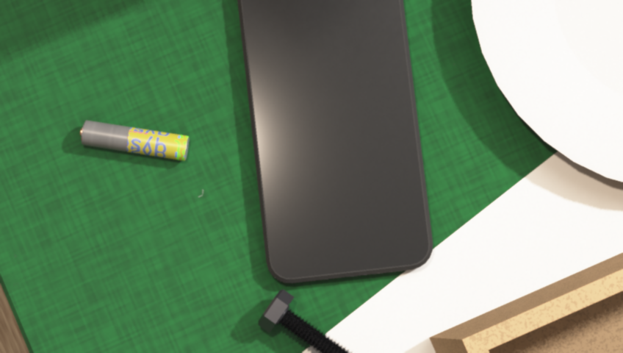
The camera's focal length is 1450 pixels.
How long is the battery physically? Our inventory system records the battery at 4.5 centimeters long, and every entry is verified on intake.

4.5 centimeters

